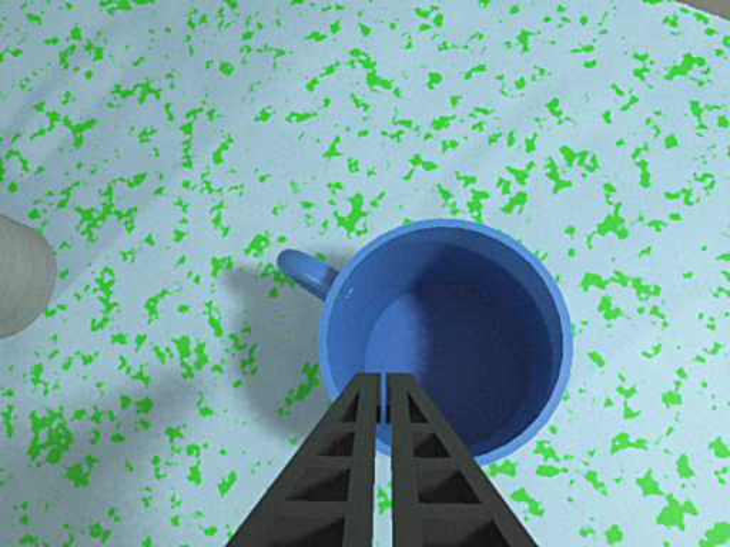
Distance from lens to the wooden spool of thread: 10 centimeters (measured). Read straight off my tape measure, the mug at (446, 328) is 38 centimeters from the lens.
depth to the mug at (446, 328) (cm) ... 38
